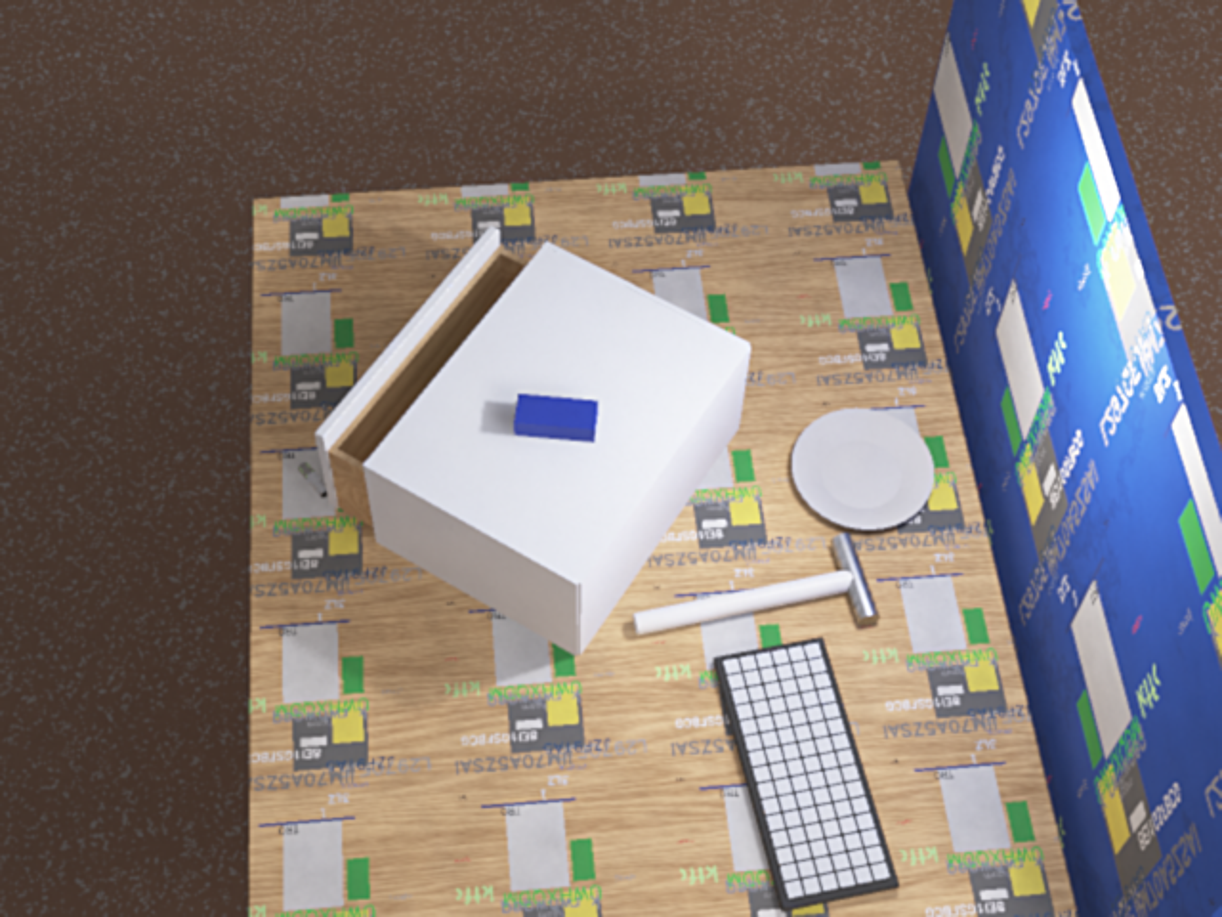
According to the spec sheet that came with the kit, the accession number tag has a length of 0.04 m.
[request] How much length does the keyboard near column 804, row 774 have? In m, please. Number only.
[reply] 0.3
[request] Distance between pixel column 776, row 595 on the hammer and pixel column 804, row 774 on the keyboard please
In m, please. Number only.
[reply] 0.22
